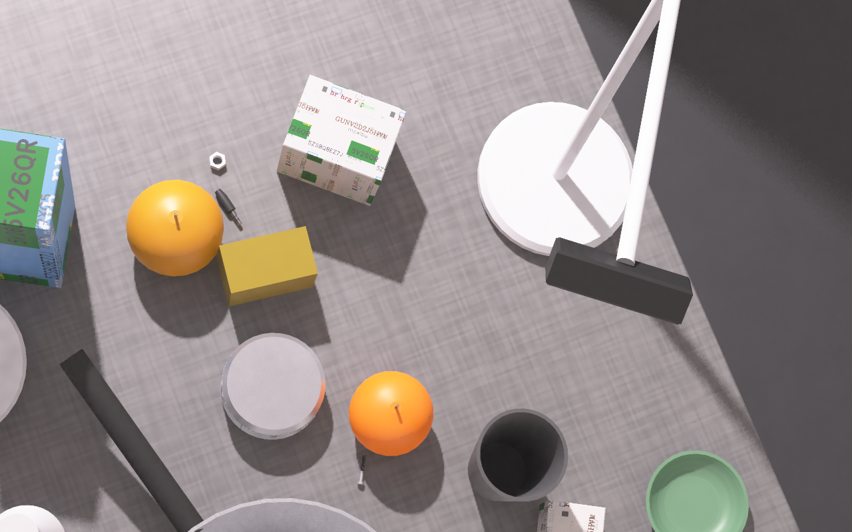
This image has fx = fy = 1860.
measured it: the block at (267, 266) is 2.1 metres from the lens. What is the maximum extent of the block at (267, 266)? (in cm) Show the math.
Depth ≈ 210.0 cm (as stated)
Edge pixels: (221, 276), (312, 255)
Size in the image = √((312 − 221)² + (276 − 255)²) = 93 px
Real size = depth × size in the image ÷ focal length = 210.0 × 93 ÷ 1860 = 10.5 cm
